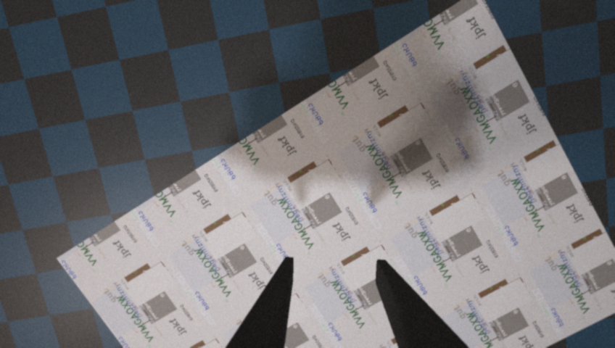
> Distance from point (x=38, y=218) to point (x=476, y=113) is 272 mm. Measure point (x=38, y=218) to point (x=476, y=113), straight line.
272 mm
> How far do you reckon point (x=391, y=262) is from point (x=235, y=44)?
159 mm
